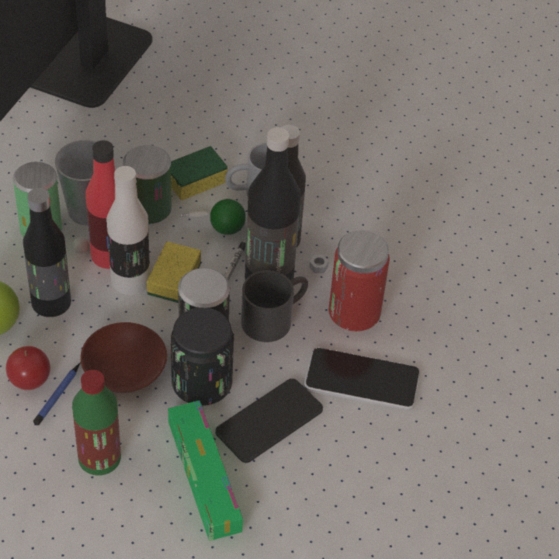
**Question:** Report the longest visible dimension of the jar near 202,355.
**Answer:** 0.14 m

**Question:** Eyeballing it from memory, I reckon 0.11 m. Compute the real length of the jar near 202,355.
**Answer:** 0.14 m

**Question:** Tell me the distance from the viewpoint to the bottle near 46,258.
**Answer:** 2 m

